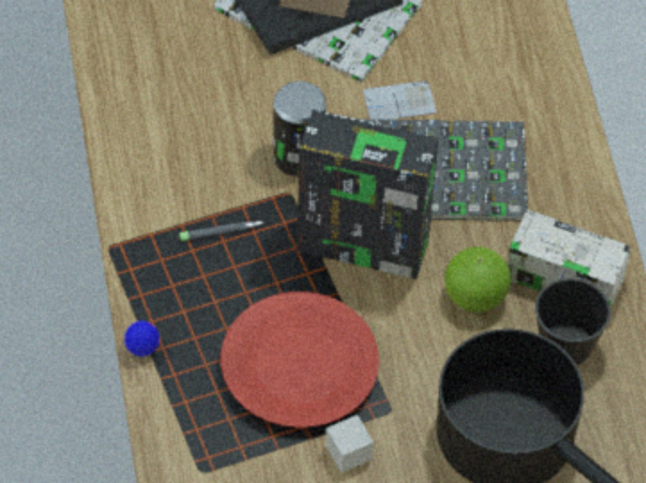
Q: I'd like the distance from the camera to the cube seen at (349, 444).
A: 3.16 m
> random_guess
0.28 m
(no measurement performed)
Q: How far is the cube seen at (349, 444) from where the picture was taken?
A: 3.16 m
